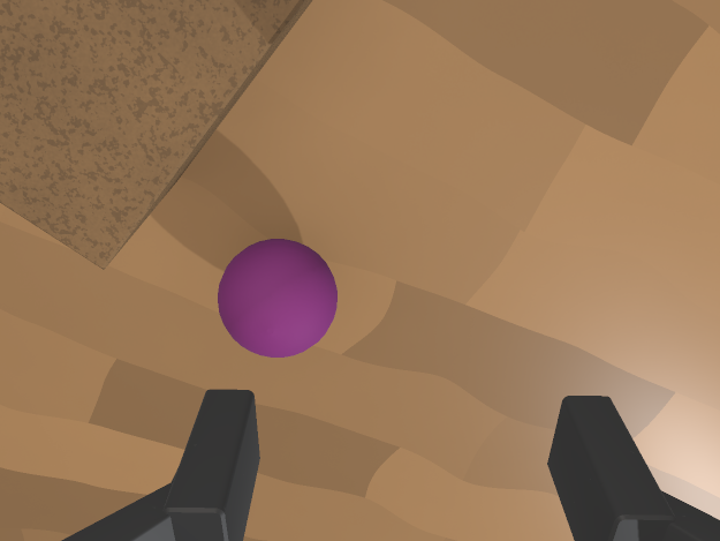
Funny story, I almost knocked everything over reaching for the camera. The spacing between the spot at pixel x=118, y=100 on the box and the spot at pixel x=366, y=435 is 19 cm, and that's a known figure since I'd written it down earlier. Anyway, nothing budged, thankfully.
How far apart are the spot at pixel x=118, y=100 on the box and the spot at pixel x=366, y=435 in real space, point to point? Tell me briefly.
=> It comes to 19 cm.
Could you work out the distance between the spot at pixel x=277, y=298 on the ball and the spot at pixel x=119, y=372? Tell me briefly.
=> I get 10.7 cm.
